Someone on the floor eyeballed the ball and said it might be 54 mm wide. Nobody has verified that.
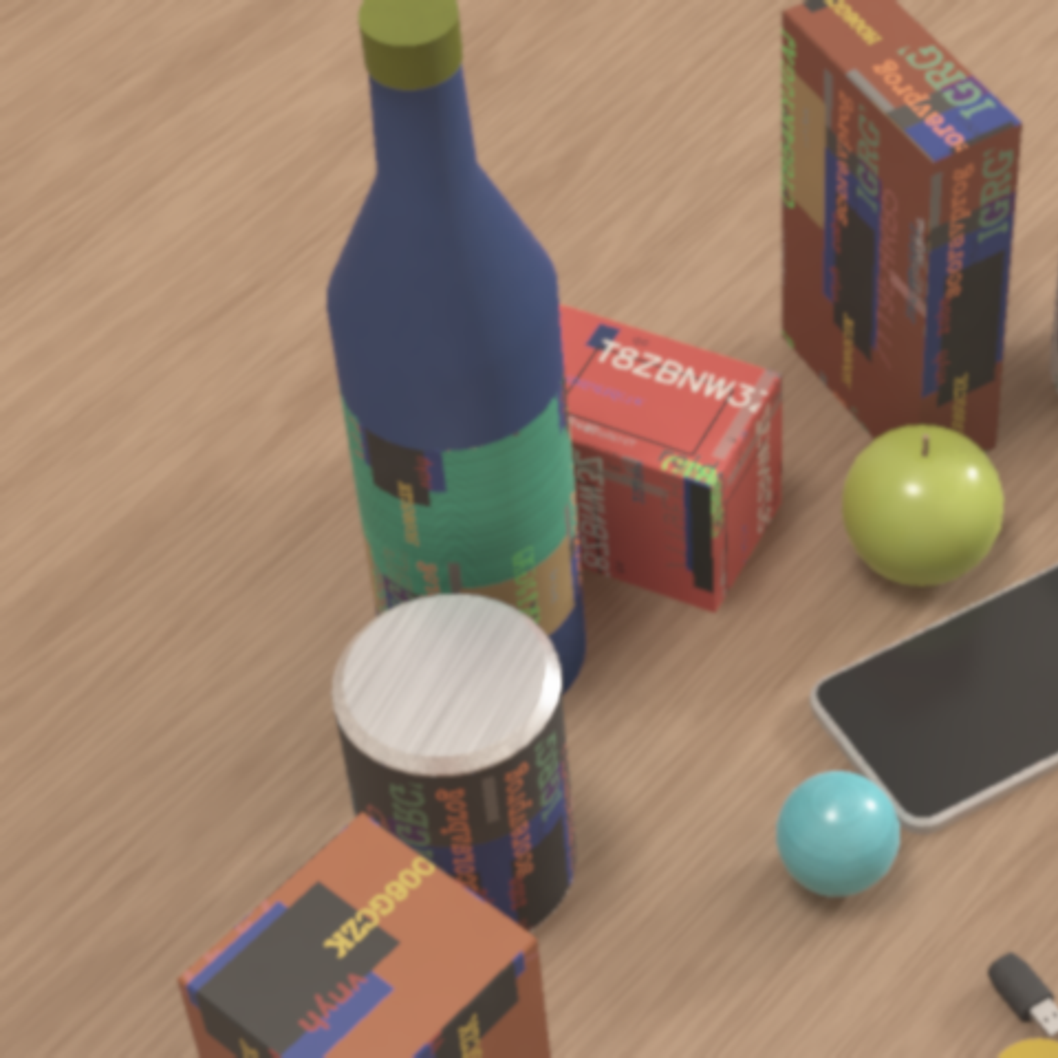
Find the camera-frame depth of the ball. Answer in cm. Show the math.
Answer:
Physical size ~ 4.1 cm
Edges: (776, 834), (898, 834)
Apparent size = 898 - 776 = 122 px
Focal length ~ 2940 px
Depth = focal length * physical size / apparent size = 2940 * 4.1 / 122 = 98.8 cm
